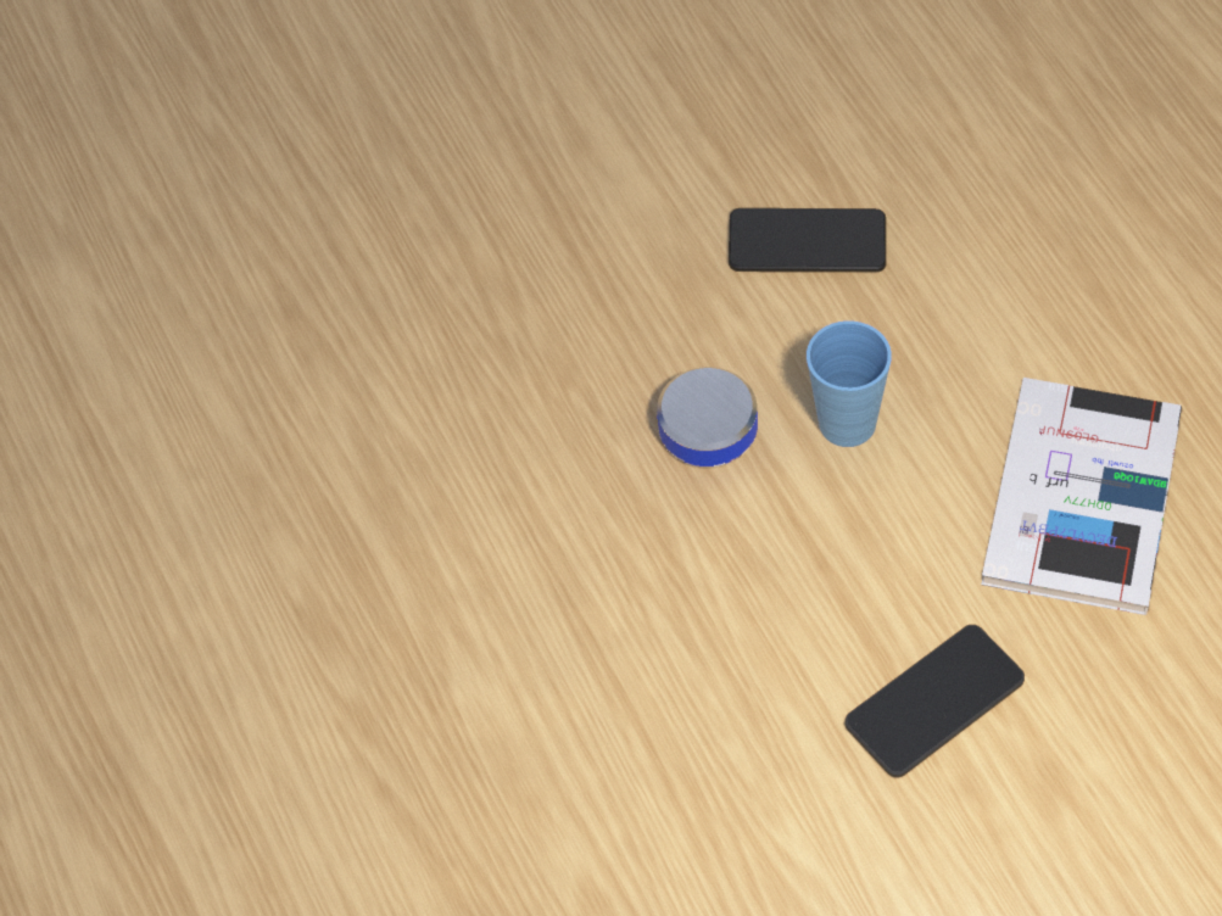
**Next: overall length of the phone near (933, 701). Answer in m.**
About 0.14 metres.

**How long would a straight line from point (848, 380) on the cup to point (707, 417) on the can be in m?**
I get 0.13 metres.

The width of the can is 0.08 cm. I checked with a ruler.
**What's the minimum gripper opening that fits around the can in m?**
About 0.08 metres, going by the photo. Is 0.08 cm a typo?

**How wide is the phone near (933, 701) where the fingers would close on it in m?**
I'd estimate 0.07 metres.

